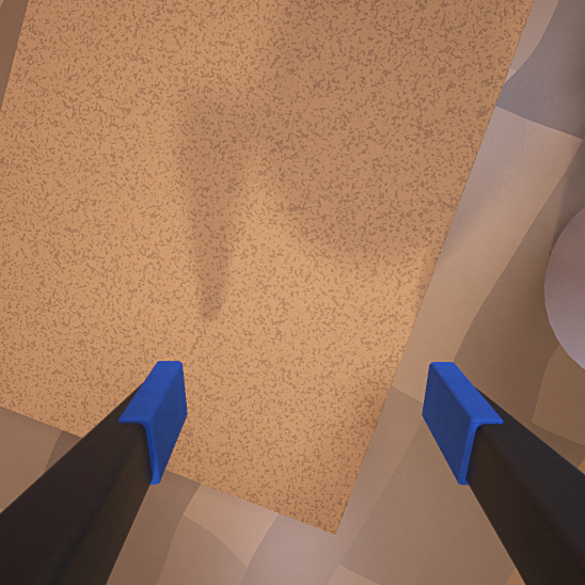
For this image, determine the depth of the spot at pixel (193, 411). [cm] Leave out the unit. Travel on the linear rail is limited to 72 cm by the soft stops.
14.9
